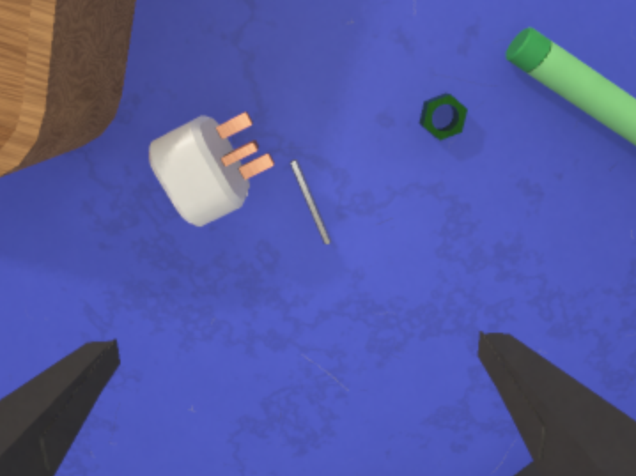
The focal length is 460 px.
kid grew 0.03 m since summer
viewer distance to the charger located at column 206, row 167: 0.19 m
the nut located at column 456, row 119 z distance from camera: 0.22 m
